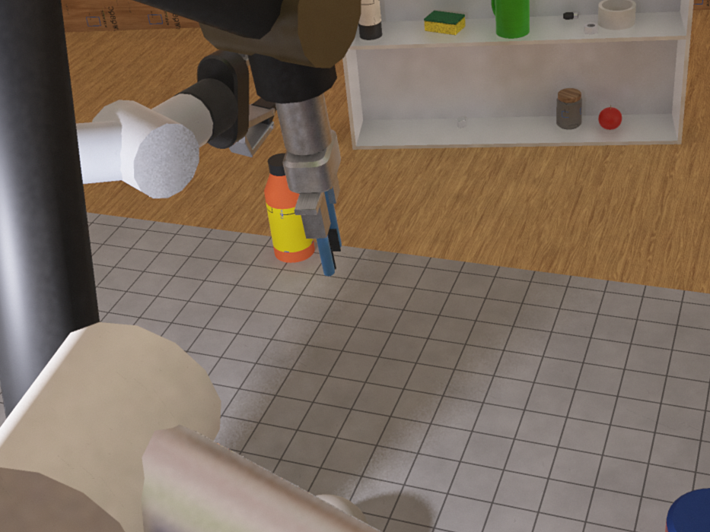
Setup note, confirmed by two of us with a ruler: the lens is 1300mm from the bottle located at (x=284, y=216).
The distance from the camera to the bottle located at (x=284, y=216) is 1300mm.
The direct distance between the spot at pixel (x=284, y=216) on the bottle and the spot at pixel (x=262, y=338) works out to 161mm.
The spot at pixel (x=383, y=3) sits 2994mm from the camera.
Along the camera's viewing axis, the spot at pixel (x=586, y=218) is 2700mm out.
